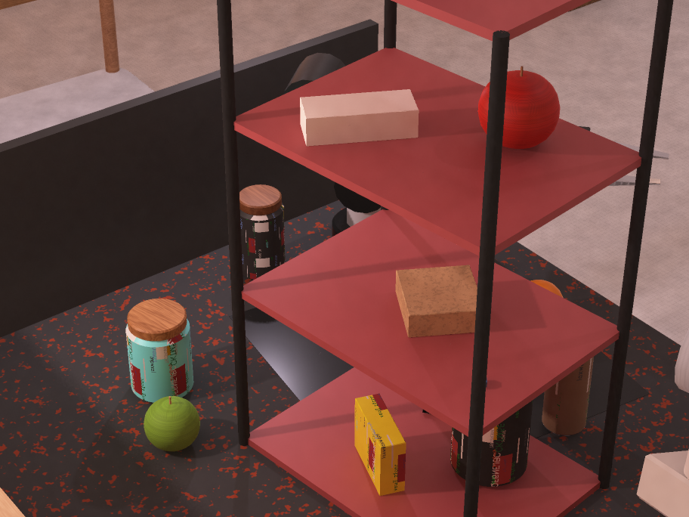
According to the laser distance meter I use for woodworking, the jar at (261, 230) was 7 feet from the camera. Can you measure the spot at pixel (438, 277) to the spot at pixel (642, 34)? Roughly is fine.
Straight line: 9 feet.
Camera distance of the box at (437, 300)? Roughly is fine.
6 feet.
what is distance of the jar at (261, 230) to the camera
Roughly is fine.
That's 7 feet.
